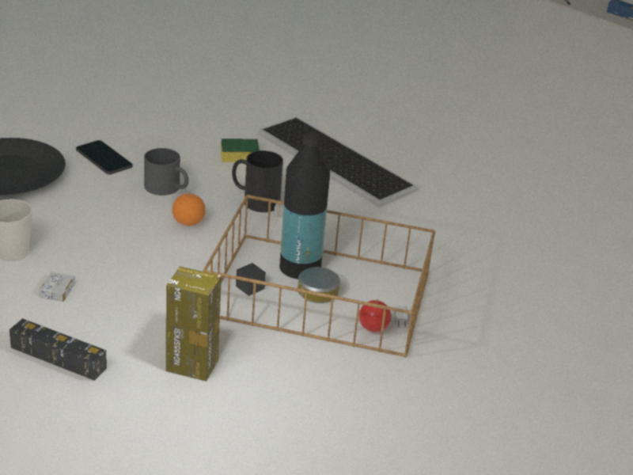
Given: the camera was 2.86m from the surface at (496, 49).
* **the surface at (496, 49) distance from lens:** 2.86m
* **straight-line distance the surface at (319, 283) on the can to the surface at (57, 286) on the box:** 0.43m
